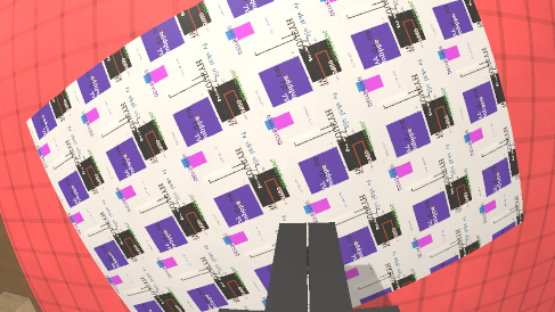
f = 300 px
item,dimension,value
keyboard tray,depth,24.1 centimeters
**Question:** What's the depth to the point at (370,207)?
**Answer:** about 16.7 centimeters

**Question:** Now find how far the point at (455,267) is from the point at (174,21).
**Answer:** about 23.5 centimeters

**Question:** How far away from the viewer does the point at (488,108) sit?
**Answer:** about 15.1 centimeters

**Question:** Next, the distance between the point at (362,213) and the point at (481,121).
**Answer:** about 9.2 centimeters

